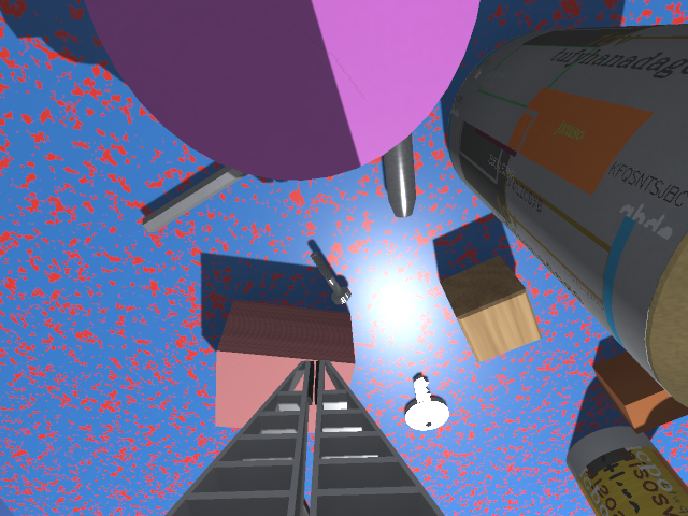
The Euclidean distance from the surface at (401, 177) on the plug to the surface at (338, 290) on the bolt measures 6.3cm.
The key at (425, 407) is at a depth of 23.8cm.
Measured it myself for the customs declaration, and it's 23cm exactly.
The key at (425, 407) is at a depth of 23cm.
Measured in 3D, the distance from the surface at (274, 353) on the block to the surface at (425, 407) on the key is 11.3cm.
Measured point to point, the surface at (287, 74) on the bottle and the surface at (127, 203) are 15.9cm apart.
